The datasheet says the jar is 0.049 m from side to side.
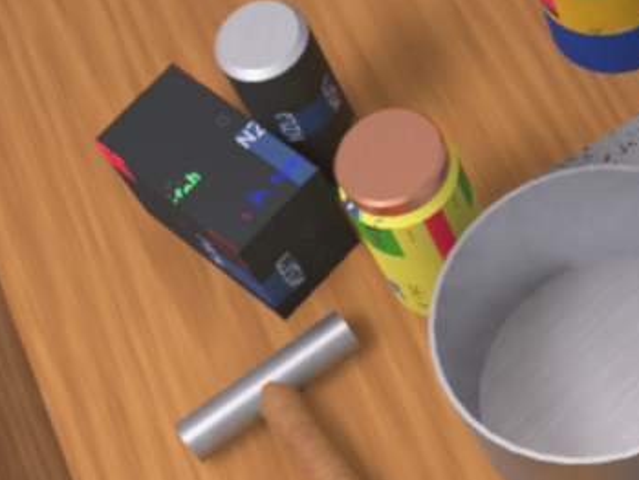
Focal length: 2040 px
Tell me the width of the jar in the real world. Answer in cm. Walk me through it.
Real size = 4.9 cm, as given
So the width is 4.9 cm.
